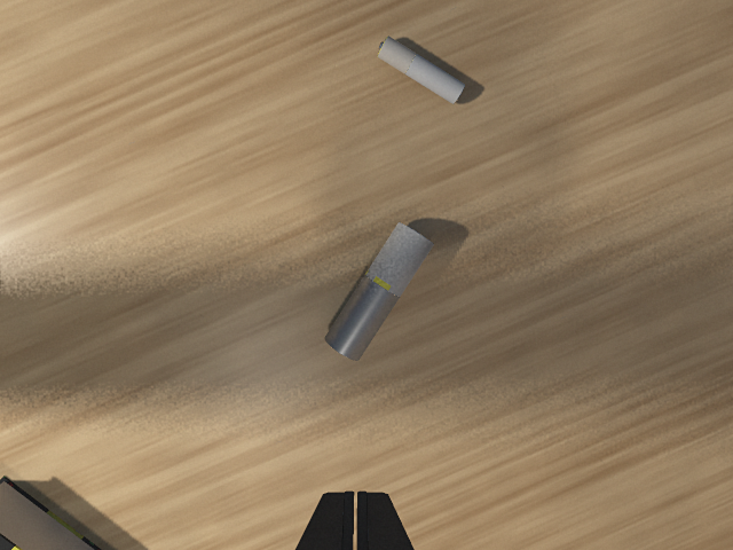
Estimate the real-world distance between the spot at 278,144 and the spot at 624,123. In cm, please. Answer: 18cm.
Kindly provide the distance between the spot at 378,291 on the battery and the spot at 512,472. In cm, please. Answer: 13.8cm.
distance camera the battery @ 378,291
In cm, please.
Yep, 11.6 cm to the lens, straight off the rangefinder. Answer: 11.6cm.
